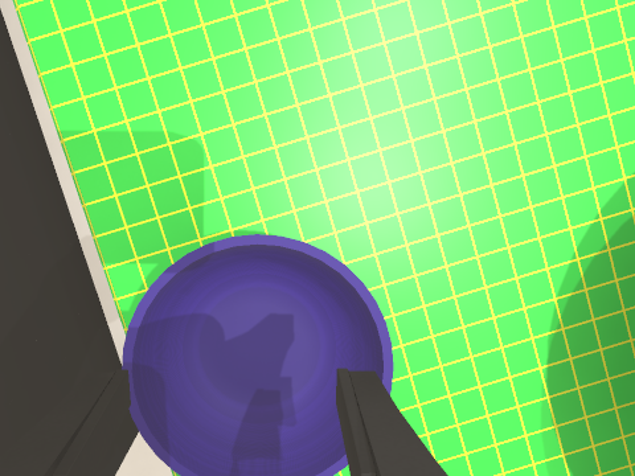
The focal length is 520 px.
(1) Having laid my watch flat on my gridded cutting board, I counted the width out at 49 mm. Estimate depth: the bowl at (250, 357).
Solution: About 181 mm.
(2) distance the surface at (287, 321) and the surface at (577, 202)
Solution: About 110 mm.
